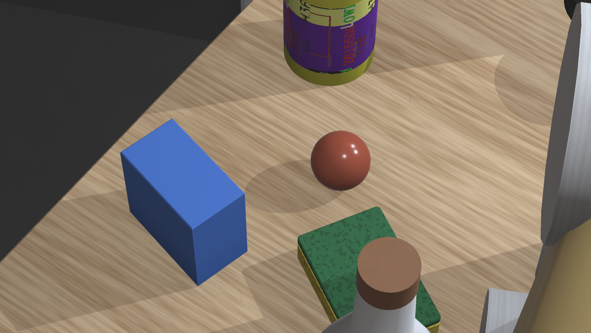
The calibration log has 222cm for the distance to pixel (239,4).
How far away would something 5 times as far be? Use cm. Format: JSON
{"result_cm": 1110}
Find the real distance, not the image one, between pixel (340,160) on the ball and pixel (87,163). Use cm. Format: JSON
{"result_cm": 106}
